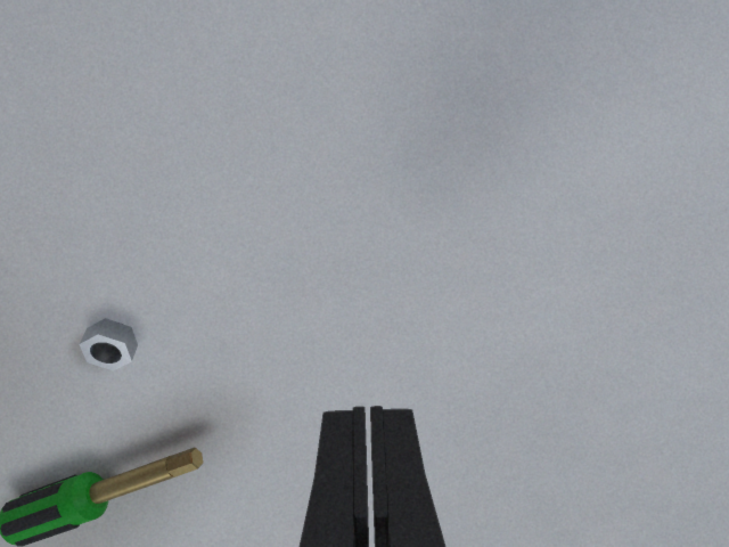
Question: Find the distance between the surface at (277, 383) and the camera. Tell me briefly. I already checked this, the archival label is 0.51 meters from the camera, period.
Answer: 0.192 meters from the camera.

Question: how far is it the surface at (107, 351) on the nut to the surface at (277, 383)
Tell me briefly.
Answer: Somewhere around 0.051 meters.

